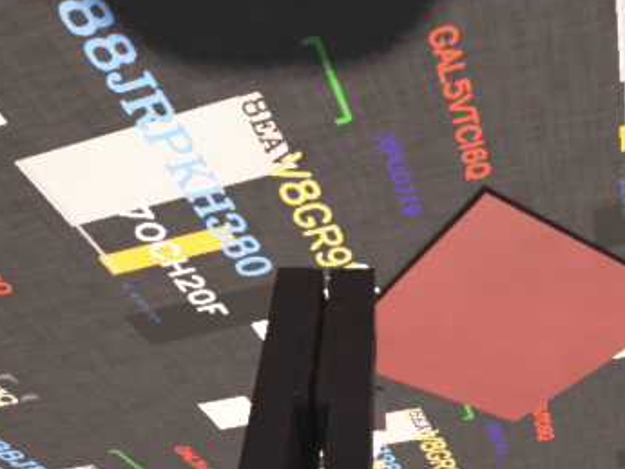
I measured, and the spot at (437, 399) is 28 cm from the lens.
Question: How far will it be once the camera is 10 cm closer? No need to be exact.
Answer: That comes to 18 cm.

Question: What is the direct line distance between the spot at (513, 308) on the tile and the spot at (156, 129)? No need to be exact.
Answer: I get 14 cm.

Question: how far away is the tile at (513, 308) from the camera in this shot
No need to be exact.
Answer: It's 23 cm away.

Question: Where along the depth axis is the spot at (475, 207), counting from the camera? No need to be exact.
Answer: 19 cm.

